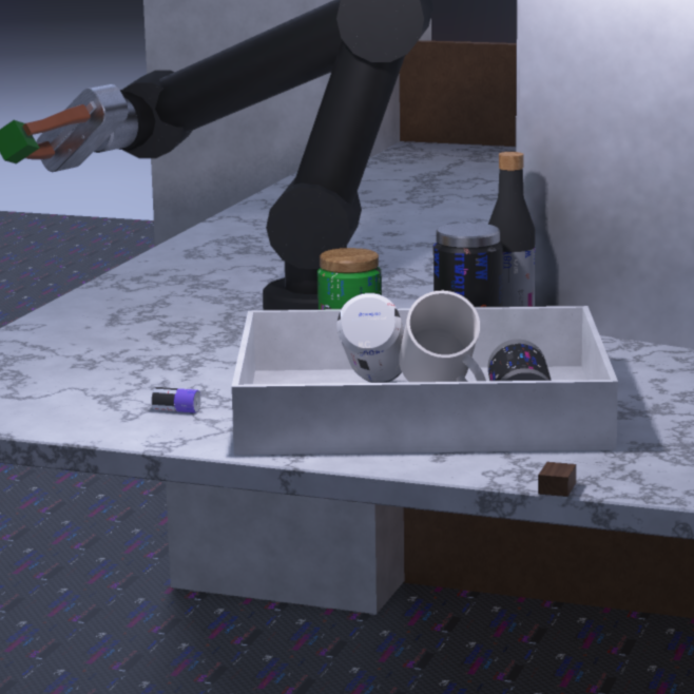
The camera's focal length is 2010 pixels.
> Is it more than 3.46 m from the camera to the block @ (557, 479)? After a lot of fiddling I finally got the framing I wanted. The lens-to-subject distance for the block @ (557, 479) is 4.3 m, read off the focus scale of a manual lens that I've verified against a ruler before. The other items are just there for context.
yes
